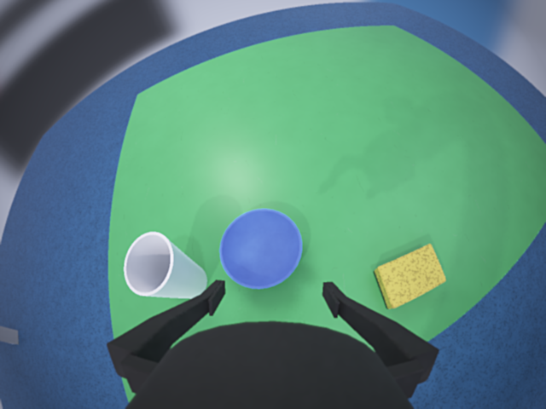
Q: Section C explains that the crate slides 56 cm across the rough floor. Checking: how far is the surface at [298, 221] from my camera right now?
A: 31.7 cm
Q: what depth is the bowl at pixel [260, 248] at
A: 30.3 cm
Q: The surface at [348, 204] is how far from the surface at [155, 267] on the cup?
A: 28.6 cm
